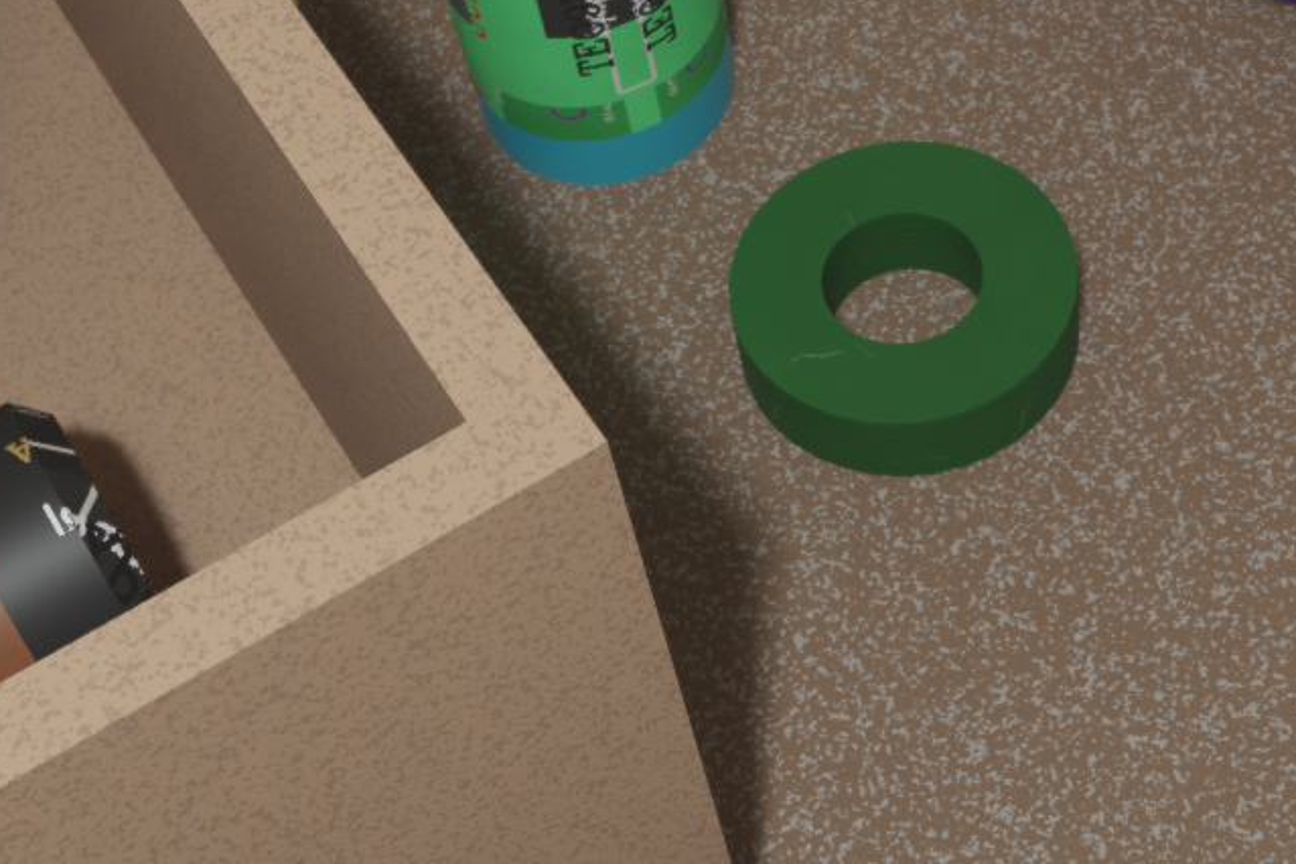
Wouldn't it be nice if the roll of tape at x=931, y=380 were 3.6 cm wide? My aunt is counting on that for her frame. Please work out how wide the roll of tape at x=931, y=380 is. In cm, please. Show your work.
Depth ~ 54.3 cm
Edge pixels: (735, 327), (1078, 289)
Size in the image = sqrt((1078 - 735)**2 + (327 - 289)**2) = 345 px
Focal length ~ 2770 px
True size = depth * size in the image / focal length = 54.3 * 345 / 2770 = 6.8 cm
